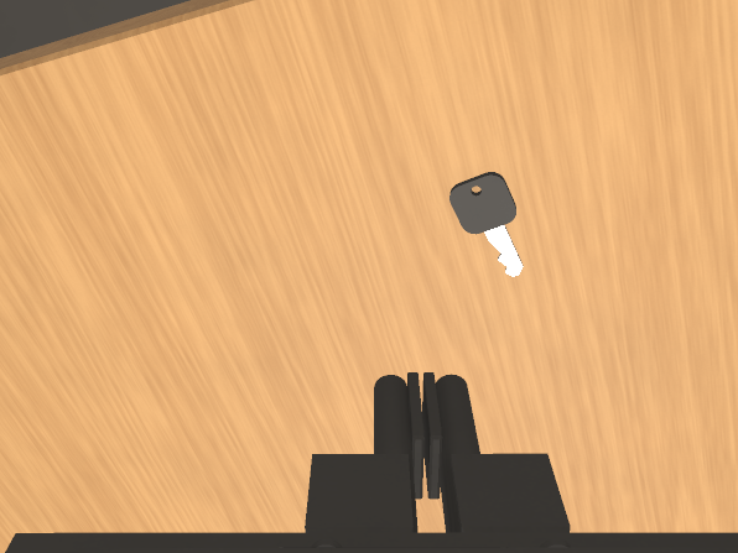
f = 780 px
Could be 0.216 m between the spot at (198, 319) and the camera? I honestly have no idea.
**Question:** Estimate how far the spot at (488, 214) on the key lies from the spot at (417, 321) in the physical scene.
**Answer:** Roughly 0.061 m

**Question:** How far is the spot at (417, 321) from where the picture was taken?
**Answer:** Roughly 0.338 m

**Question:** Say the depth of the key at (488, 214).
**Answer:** Roughly 0.302 m

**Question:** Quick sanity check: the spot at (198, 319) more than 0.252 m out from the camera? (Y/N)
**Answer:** Y

